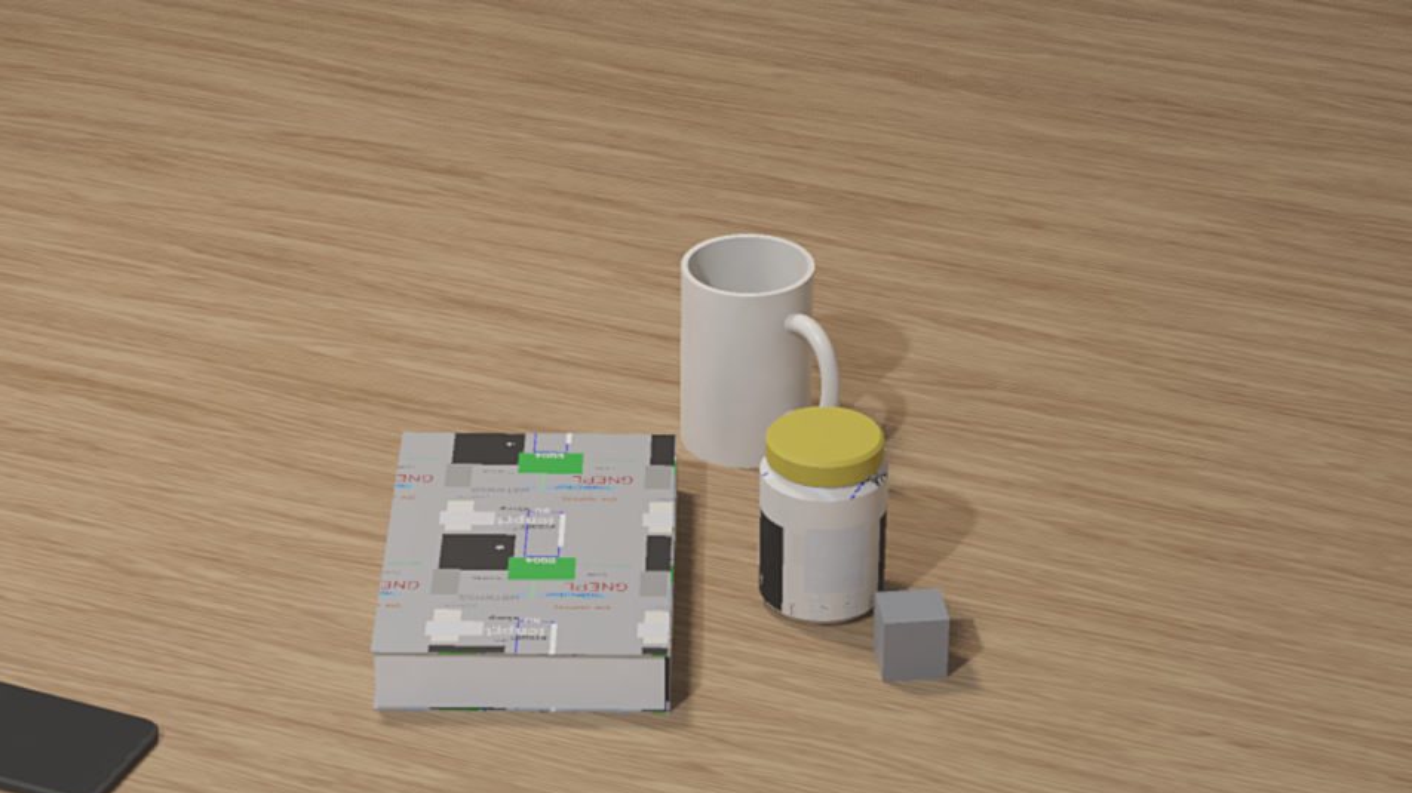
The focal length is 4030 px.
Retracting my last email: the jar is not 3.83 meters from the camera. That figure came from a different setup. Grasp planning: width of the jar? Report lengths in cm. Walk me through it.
Distance from the camera ≈ 201.2 cm
Opposite edges: (759, 514), (885, 516)
Apparent span = √((885 − 759)² + (516 − 514)²) = 126 px
Real span = distance from the camera × apparent span / focal length = 201.2 × 126 / 4030 = 6.3 cm
